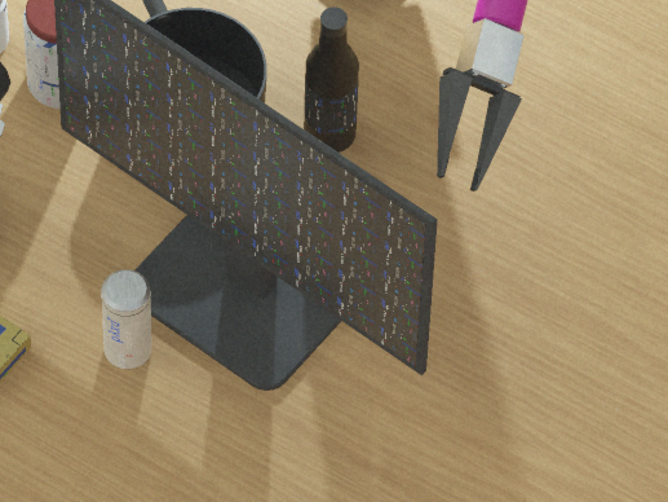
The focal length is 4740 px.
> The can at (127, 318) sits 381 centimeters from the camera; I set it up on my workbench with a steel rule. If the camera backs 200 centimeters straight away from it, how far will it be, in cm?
Going by the figure you gave, it's 581 centimeters.
